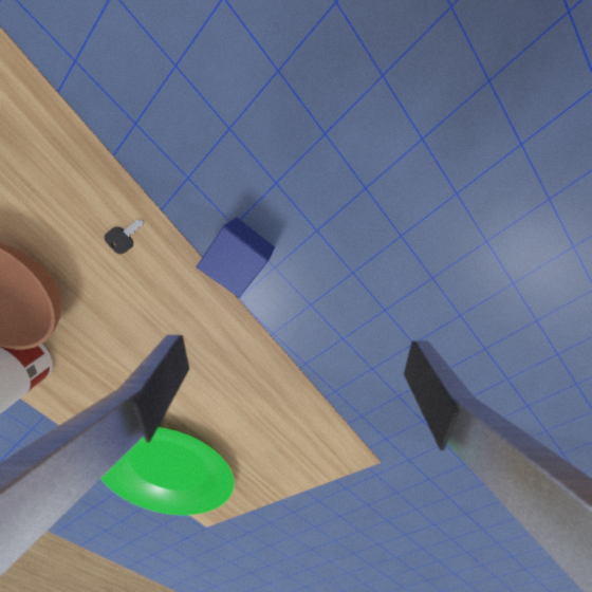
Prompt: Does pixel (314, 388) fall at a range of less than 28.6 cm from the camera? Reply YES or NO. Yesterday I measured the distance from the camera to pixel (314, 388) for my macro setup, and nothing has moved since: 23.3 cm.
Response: YES

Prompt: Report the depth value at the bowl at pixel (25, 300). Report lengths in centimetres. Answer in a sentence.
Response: The distance from the camera to the bowl at pixel (25, 300) is 20.6 cm.

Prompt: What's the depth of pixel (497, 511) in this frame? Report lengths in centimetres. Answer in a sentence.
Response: Pixel (497, 511) sits 29.6 cm from the camera.

